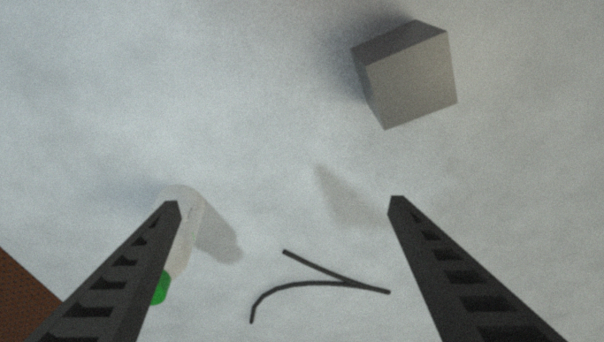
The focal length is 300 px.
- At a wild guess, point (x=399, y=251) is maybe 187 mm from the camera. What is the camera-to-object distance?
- 343 mm
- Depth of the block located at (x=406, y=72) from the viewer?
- 183 mm
